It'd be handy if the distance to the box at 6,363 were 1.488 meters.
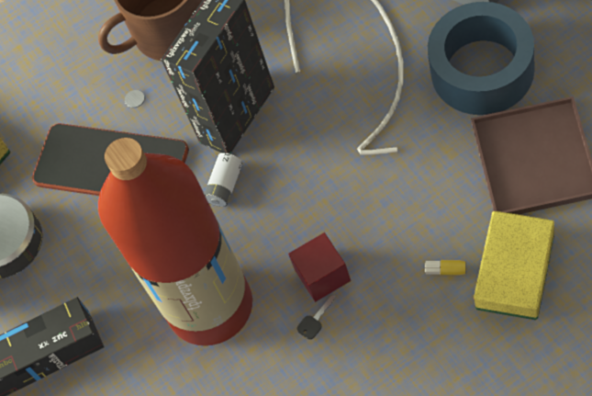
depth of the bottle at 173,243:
1.157 meters.
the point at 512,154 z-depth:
1.389 meters.
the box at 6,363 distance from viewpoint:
1.335 meters.
